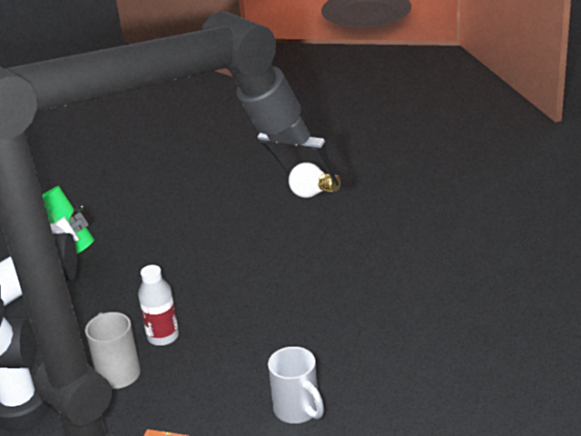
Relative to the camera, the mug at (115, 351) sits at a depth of 1.62m.
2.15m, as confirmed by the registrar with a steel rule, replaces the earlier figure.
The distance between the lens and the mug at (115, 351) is 2.15m.
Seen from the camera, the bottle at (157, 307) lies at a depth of 2.24m.
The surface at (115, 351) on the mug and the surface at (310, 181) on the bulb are 0.52m apart.
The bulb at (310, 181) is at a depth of 2.14m.
